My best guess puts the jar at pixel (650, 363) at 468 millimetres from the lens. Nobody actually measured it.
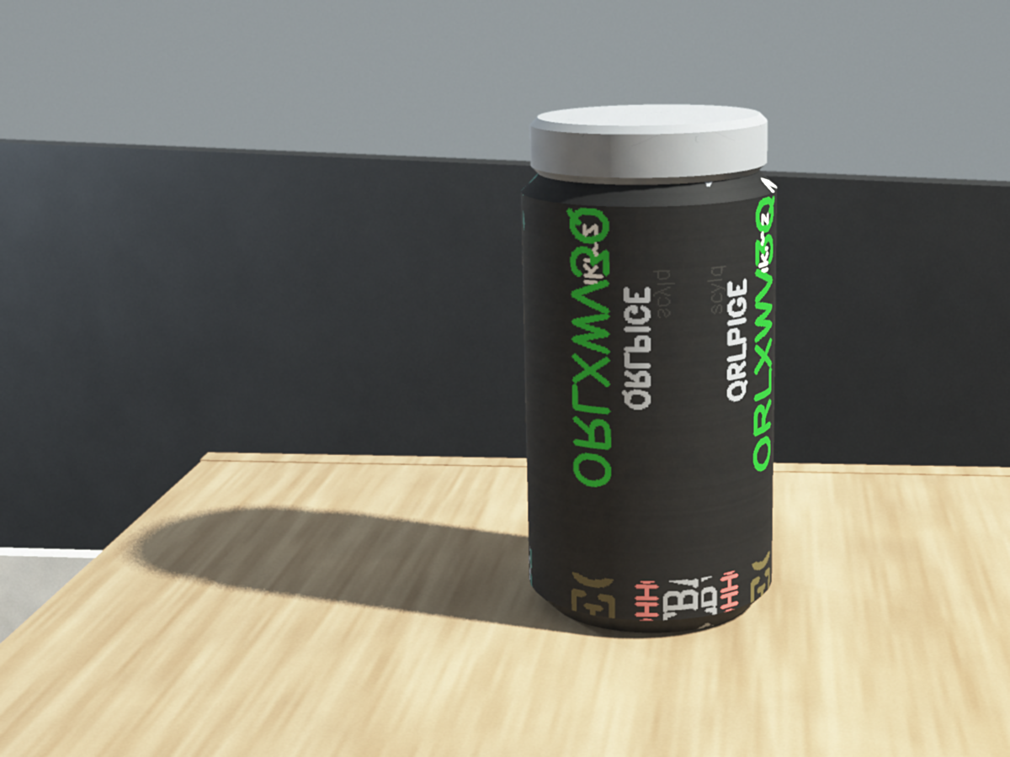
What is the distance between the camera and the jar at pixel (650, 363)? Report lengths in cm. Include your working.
Real span: about 14.3 cm
Opposite edges: (648, 105), (648, 632)
Span in the image = 632 - 105 = 527 px
Focal length: about 1780 px
Depth = focal length * real span / span in the image = 1780 * 14.3 / 527 = 48.3 cm
